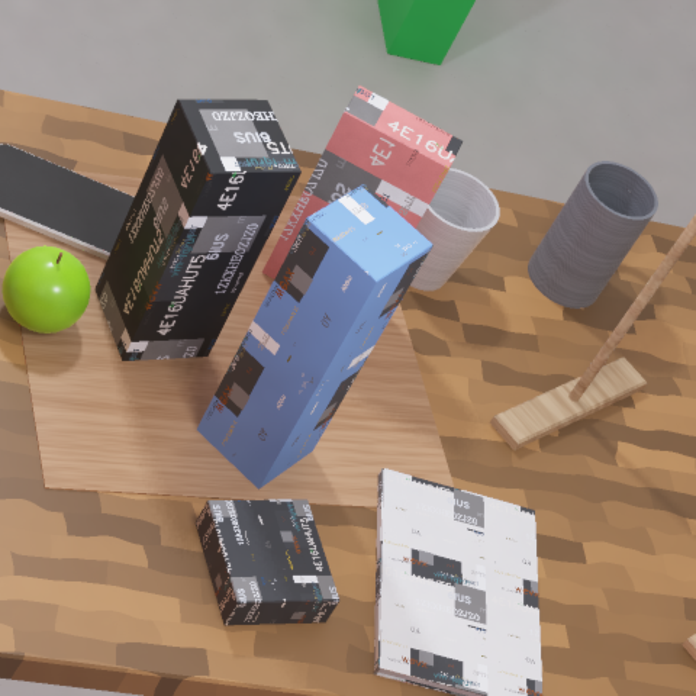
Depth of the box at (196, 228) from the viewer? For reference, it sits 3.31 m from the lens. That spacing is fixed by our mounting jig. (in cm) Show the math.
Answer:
Distance = 331.0 cm (given)
There's nothing to calculate: the depth is 331.0 cm.
